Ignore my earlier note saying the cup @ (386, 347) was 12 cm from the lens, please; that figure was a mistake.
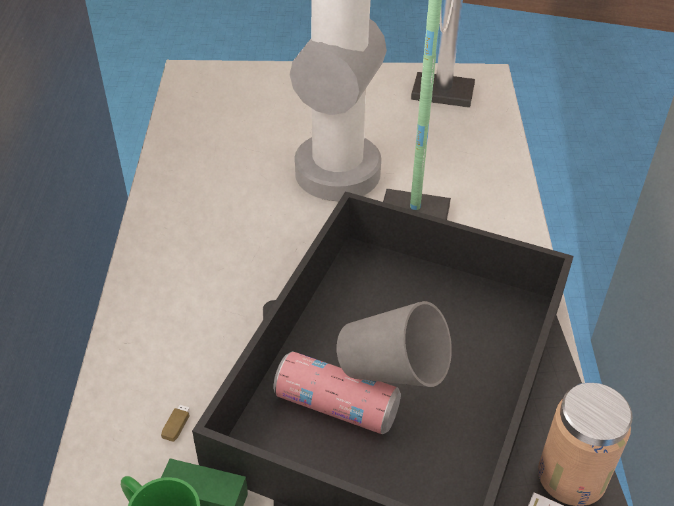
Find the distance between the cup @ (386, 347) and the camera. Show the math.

Physical span ≈ 7.6 cm
Endpoints: (390, 382), (398, 308)
Span in the image = sqrt((398 - 390)^2 + (382 - 308)^2) = 74 px
Focal length ≈ 860 px
Depth = focal length * physical span / span in the image = 860 * 7.6 / 74 = 88.3 cm
